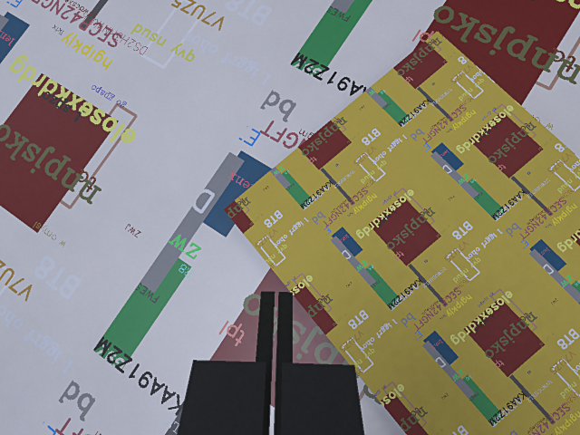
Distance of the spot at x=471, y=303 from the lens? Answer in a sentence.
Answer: Along the camera's viewing axis, the spot at x=471, y=303 is 26.3 centimeters out.
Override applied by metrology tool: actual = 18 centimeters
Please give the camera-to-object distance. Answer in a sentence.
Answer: The spot at x=471, y=303 is at a depth of 18 centimeters.
